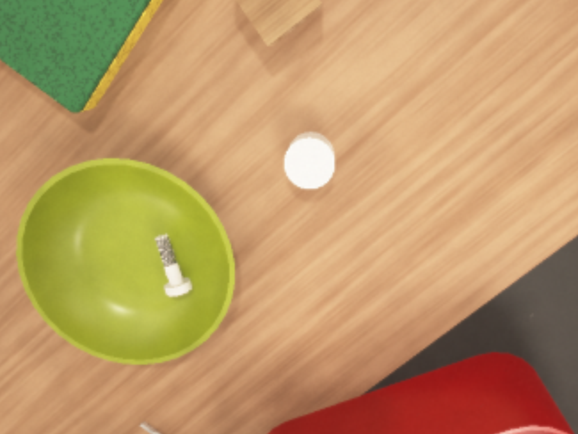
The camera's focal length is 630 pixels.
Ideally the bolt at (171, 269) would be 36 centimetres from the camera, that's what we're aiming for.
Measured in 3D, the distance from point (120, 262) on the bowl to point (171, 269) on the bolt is 3.6 centimetres.
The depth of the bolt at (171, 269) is 35.5 centimetres.
